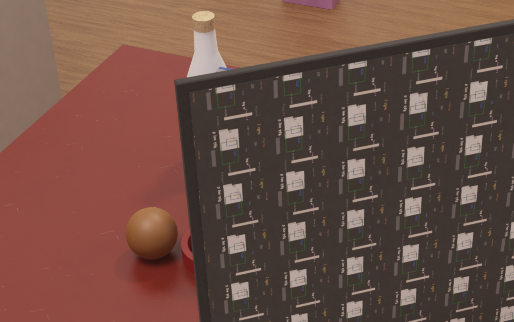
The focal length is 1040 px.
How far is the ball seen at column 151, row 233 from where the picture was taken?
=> About 1.3 m.
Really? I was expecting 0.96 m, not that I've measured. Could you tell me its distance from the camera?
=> About 1.3 m.
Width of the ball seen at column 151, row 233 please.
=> About 0.07 m.
